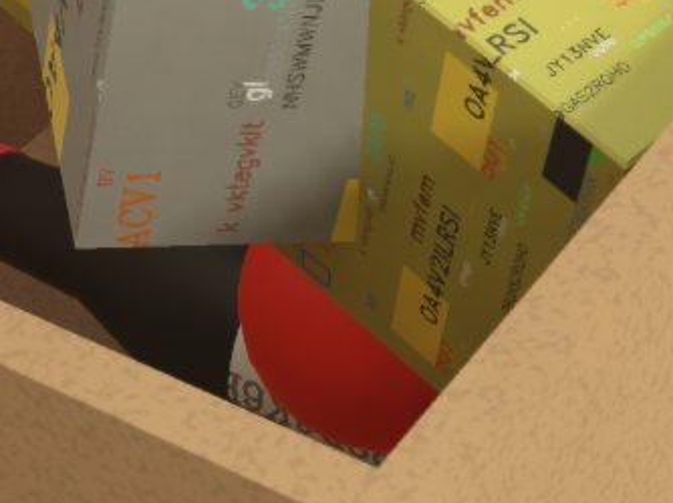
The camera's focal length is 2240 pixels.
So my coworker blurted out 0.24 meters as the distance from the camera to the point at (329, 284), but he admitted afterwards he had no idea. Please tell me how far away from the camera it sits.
I'd estimate 0.442 meters.
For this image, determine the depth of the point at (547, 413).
0.298 meters, roughly.
